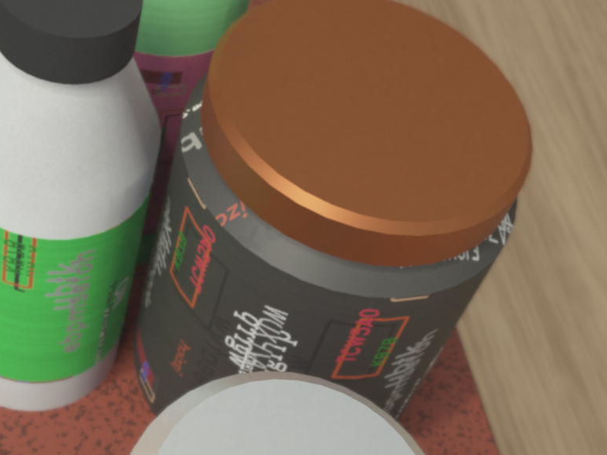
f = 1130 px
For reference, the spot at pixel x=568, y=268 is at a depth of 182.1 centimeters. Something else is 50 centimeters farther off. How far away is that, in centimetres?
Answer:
232.1 centimeters.
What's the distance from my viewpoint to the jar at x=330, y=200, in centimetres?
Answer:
32.4 centimeters.
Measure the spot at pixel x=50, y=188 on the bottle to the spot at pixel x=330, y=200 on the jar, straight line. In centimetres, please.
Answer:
8.6 centimeters.
